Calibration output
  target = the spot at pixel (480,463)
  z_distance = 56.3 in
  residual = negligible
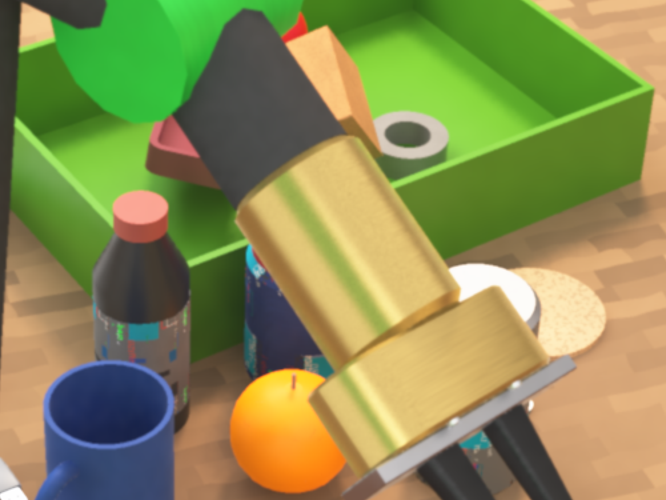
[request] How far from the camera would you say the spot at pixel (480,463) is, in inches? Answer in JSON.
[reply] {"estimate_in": 56.3}
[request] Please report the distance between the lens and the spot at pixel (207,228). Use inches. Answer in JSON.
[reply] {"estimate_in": 65.9}
